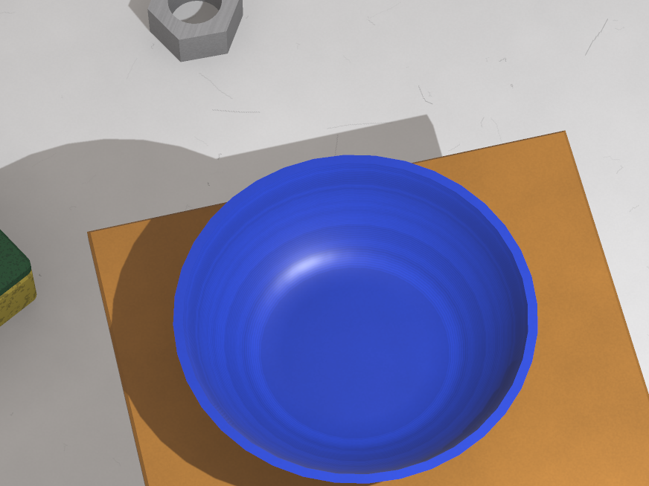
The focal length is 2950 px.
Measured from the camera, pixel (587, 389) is 36.6 inches away.
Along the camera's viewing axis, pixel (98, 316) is 43 inches out.
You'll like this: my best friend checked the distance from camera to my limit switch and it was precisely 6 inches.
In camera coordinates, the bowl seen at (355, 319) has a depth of 36.8 inches.
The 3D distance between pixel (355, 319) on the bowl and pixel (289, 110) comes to 8.4 inches.
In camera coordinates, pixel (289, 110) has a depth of 44.6 inches.
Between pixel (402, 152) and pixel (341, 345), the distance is 8.1 inches.
